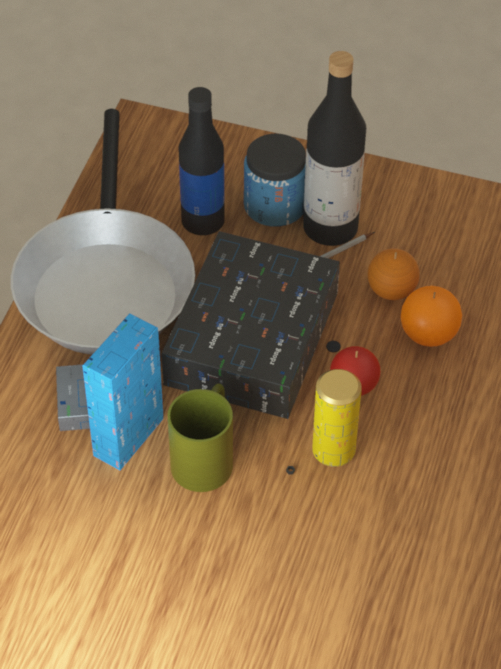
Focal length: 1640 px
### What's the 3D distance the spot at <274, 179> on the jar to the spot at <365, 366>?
approx 0.31 metres

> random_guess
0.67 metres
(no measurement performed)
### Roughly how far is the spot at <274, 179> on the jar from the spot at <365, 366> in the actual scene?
Close to 0.31 metres.

